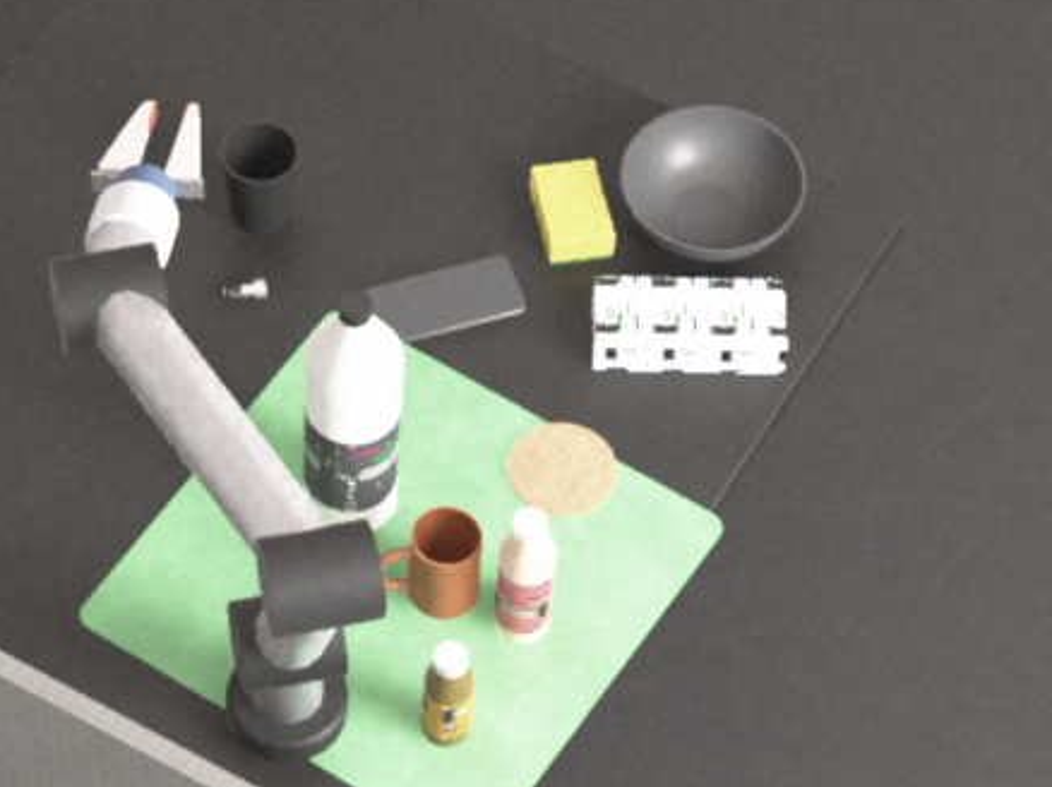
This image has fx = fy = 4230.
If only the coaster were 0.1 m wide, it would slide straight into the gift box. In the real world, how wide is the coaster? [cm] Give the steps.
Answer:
Depth ≈ 402.6 cm
Edges: (507, 469), (616, 469)
Size in pixels = 616 - 507 = 109 px
Physical size = depth * size in pixels / focal length = 402.6 * 109 / 4230 = 10.4 cm
